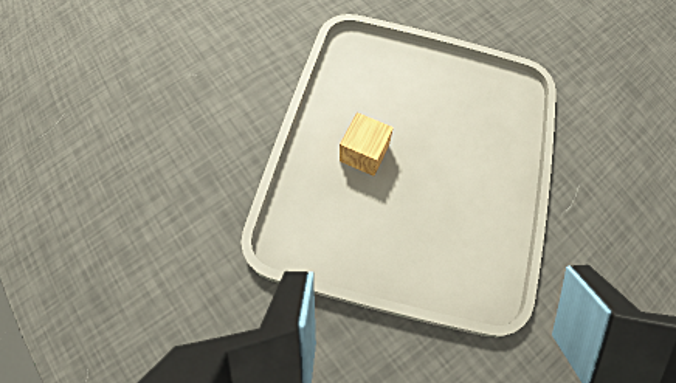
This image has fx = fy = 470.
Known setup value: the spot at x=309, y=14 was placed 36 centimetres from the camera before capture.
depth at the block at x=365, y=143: 28.6 centimetres.
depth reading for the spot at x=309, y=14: 36 centimetres.
